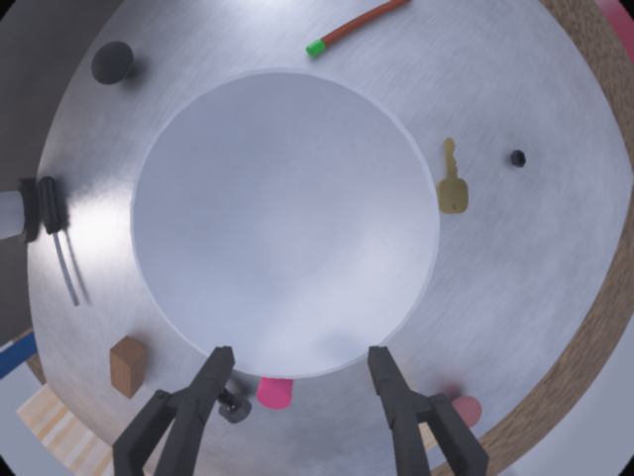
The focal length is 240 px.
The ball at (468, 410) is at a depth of 15.8 centimetres.
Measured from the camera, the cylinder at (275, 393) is 12.1 centimetres away.
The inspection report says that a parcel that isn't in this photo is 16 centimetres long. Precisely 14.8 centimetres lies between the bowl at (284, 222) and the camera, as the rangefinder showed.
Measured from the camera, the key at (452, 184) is 14.3 centimetres away.
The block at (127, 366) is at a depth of 14.8 centimetres.
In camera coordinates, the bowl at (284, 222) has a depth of 14.8 centimetres.
